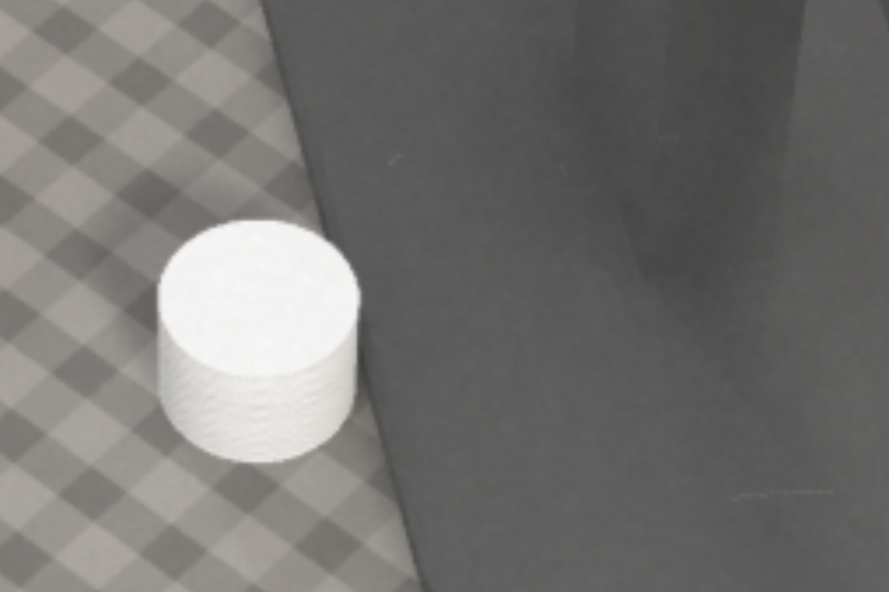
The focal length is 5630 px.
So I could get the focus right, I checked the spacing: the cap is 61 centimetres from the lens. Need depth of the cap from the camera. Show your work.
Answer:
Depth = 61.0 cm, as given
So the depth is 61.0 cm.
